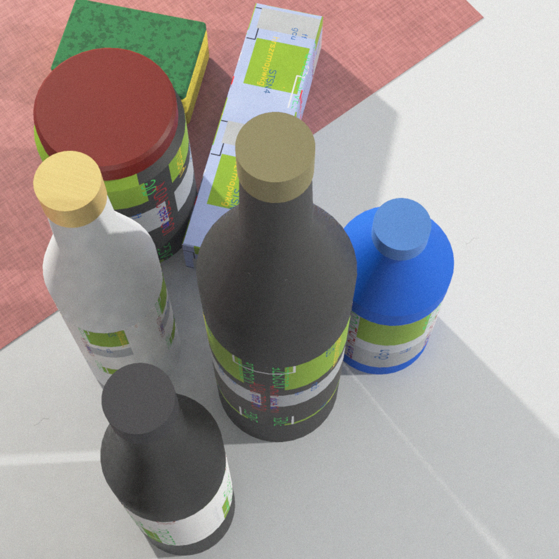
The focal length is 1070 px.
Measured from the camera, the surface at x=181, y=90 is 71.3 cm away.
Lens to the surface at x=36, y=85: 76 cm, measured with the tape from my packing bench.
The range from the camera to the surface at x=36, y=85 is 76 cm.
